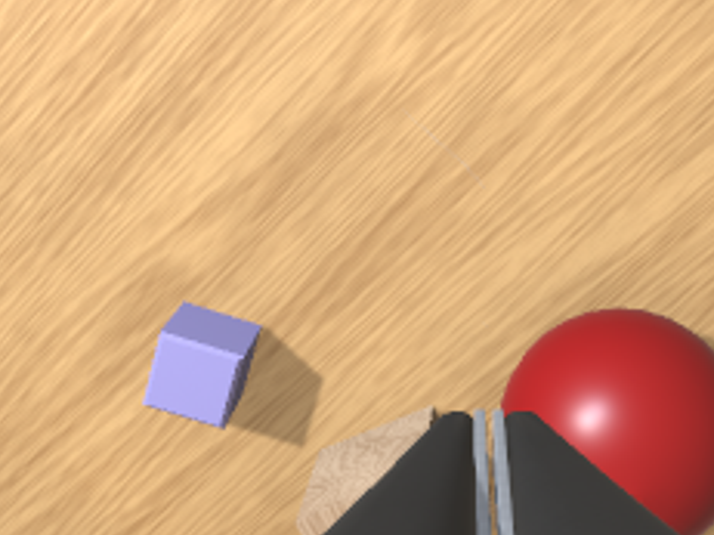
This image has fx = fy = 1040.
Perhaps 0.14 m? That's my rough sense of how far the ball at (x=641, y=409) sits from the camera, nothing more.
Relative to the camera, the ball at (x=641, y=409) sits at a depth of 0.246 m.
